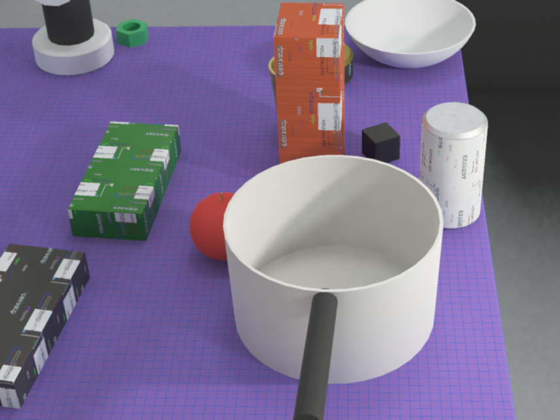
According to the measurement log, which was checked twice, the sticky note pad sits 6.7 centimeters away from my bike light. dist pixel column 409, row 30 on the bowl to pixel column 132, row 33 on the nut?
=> 37.5 centimeters
